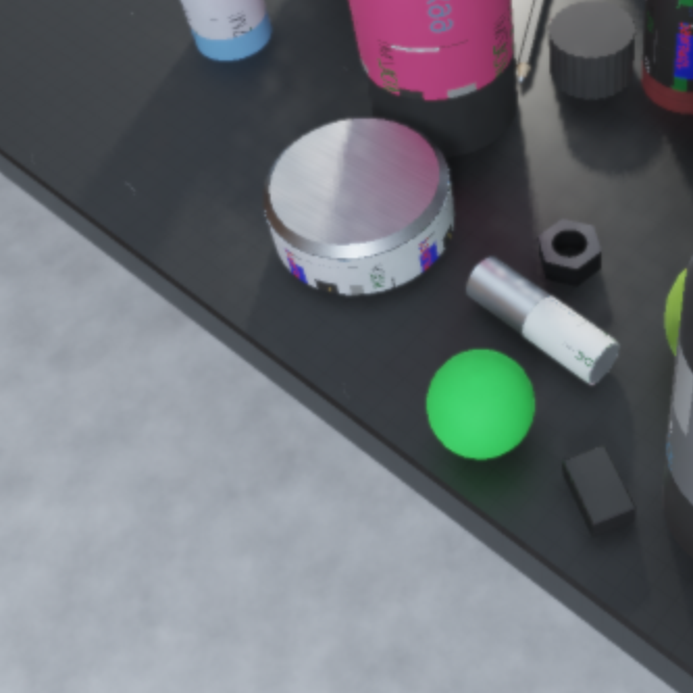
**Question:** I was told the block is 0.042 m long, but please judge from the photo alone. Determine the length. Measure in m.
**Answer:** 0.031 m

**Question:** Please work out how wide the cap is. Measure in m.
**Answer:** 0.042 m

